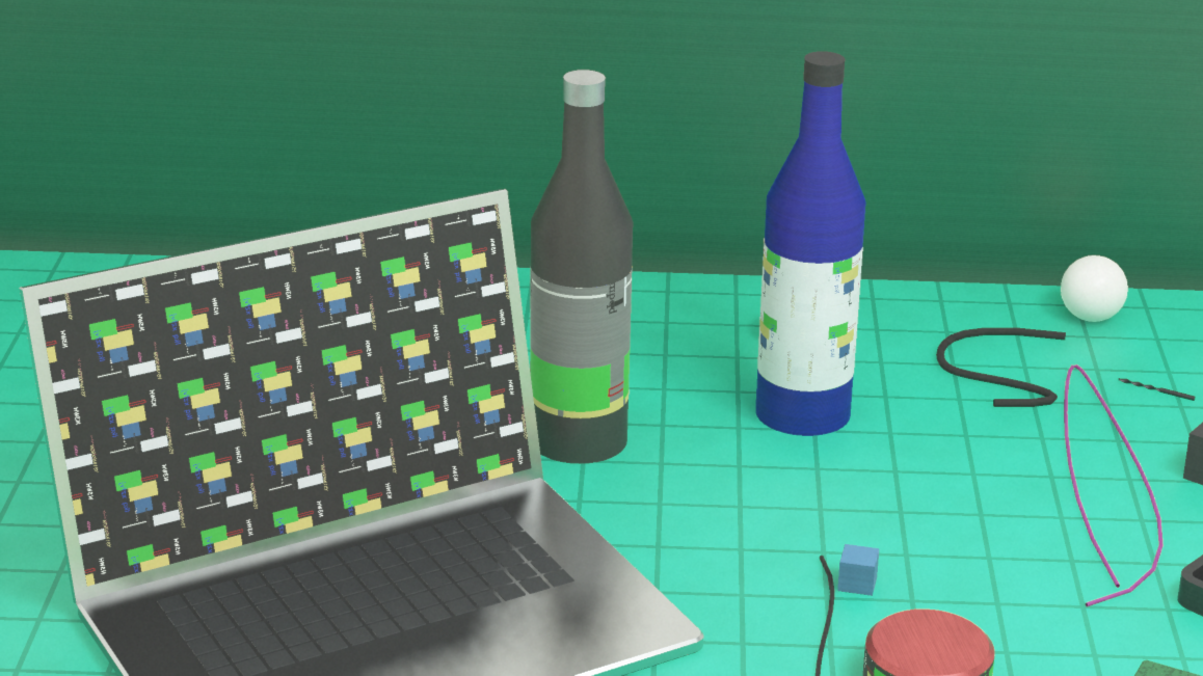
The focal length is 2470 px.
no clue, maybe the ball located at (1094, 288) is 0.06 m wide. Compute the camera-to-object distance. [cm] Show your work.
Real size ≈ 5.5 cm
Endpoints: (1061, 288), (1126, 288)
Size in pixels = 1126 - 1061 = 65 px
Distance from the camera = focal length × real size / size in pixels = 2470 × 5.5 / 65 = 209.0 cm
